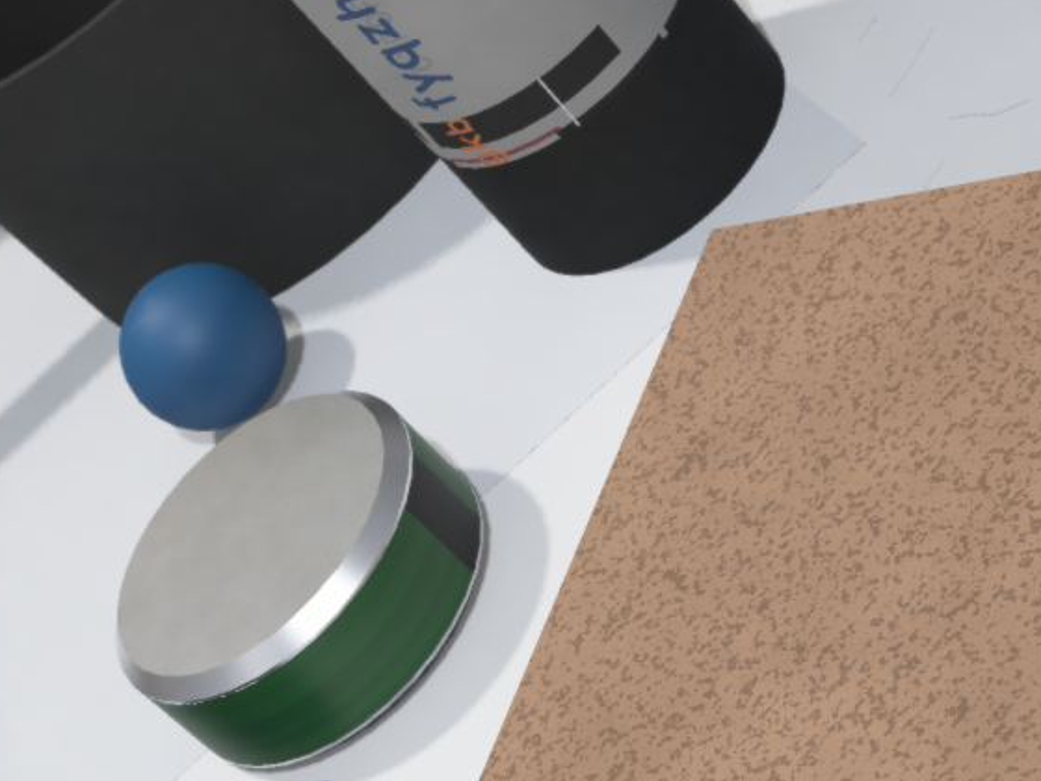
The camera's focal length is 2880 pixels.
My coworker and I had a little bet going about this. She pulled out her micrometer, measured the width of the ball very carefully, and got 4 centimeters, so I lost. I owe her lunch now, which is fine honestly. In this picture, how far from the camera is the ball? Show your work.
Physical size = 4.0 cm (your figure)
Edges: (119, 347), (285, 347)
Apparent size = 285 − 119 = 166 px
Distance = focal length × physical size / apparent size = 2880 × 4.0 / 166 = 69.4 cm
